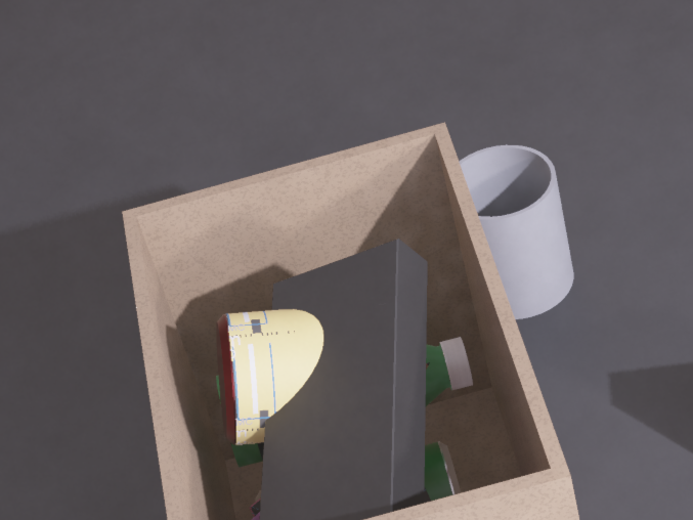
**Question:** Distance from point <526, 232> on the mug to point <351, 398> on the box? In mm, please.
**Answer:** 303 mm

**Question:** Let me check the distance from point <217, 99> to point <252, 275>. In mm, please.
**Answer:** 433 mm

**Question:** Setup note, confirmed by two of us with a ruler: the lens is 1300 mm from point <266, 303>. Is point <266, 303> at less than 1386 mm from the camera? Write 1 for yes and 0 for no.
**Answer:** 1

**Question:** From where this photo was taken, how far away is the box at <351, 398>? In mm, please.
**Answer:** 1113 mm

